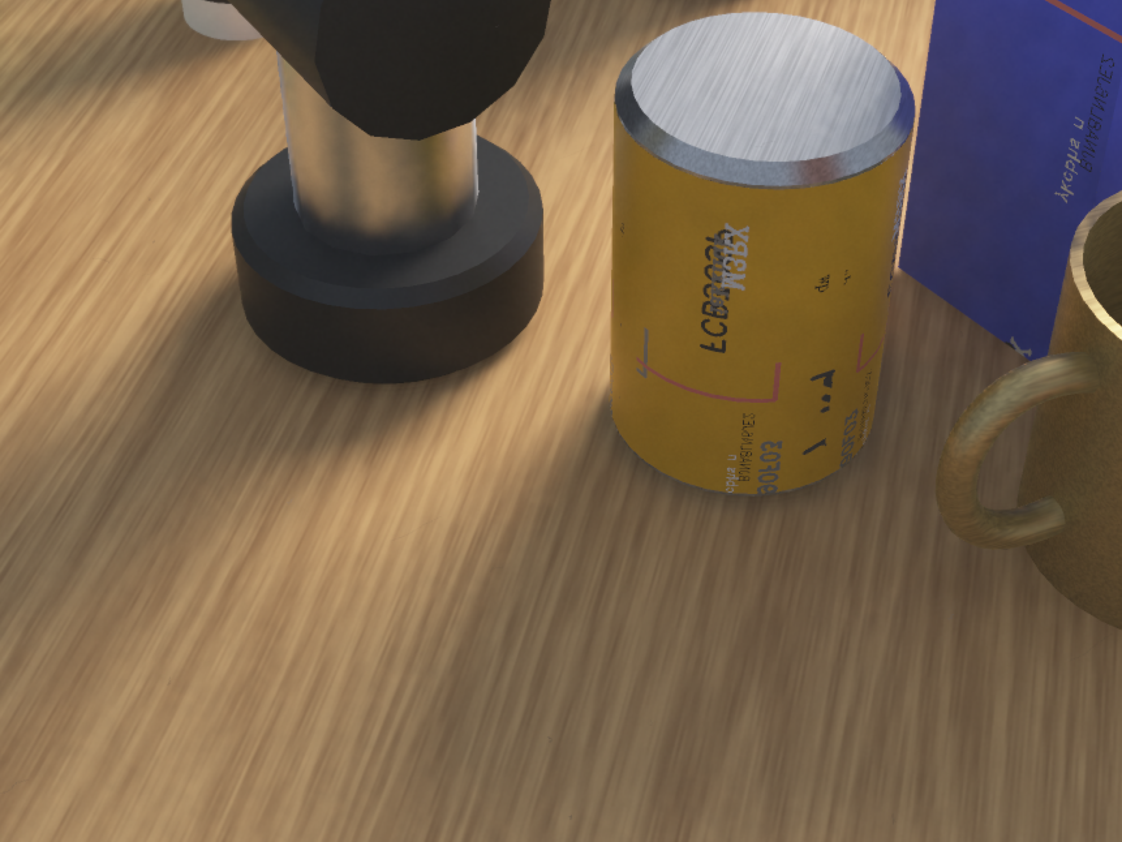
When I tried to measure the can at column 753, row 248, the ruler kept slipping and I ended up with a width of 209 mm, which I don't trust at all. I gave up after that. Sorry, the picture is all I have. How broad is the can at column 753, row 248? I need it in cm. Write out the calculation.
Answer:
Depth ≈ 48.5 cm
Opposite edges: (613, 234), (893, 273)
Size in pixels = √((893 − 613)² + (273 − 234)²) = 283 px
Focal length ≈ 1920 px
Real size = depth × size in pixels ÷ focal length = 48.5 × 283 ÷ 1920 = 7.1 cm
